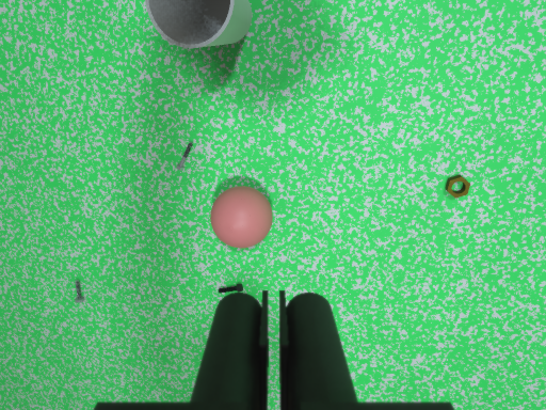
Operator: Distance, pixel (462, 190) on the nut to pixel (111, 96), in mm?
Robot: 394 millimetres
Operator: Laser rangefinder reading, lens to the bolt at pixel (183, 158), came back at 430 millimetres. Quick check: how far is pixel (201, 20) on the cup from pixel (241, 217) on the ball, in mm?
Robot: 199 millimetres
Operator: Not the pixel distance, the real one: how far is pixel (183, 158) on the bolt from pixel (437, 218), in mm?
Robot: 284 millimetres
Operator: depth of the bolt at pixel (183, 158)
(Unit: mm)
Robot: 430 millimetres
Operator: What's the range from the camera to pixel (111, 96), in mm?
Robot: 433 millimetres
